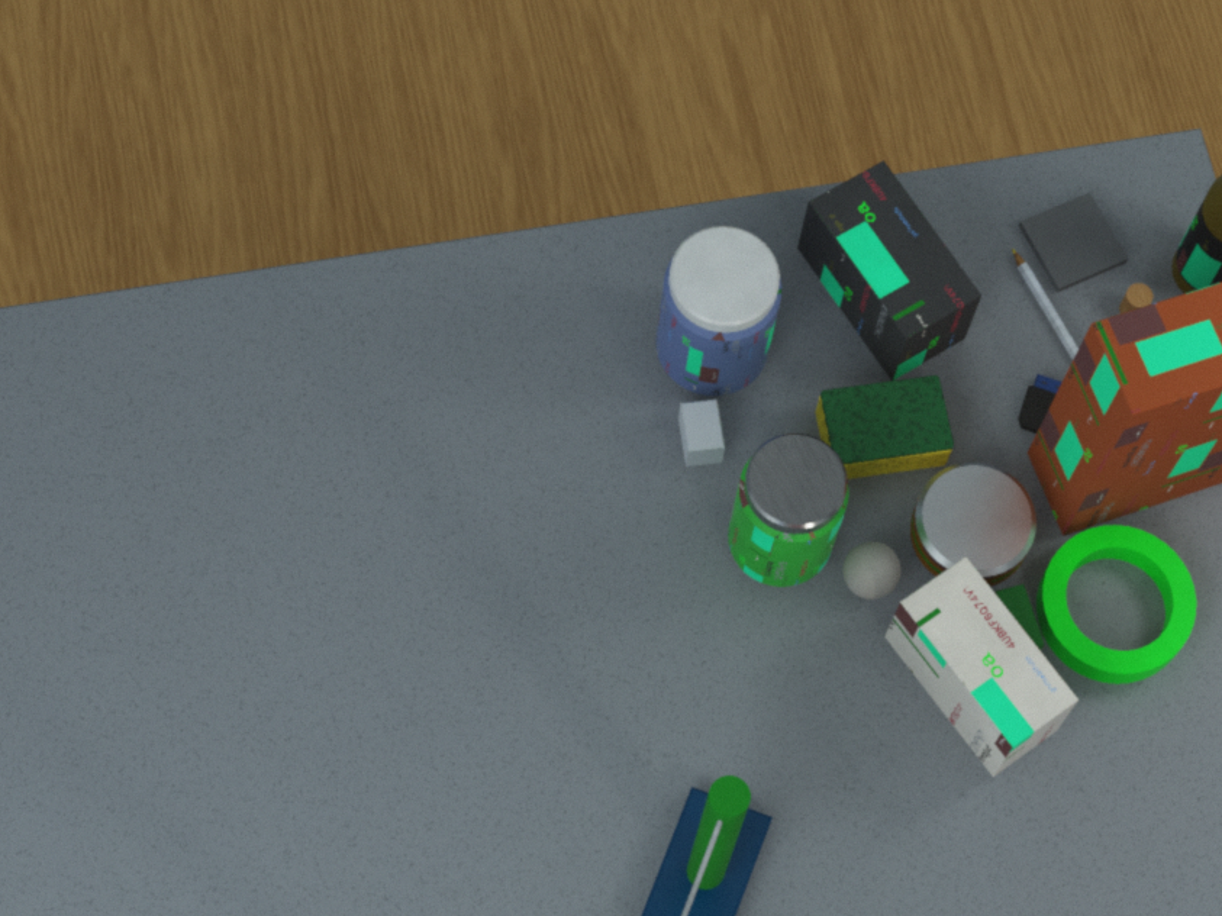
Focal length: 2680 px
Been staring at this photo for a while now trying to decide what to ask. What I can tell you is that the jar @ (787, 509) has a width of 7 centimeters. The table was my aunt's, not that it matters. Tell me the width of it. 7 centimeters.
